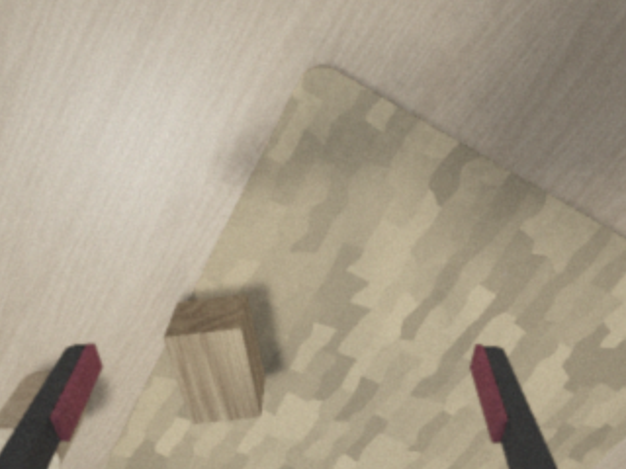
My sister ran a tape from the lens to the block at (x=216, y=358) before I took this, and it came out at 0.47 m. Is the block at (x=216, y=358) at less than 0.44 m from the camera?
No
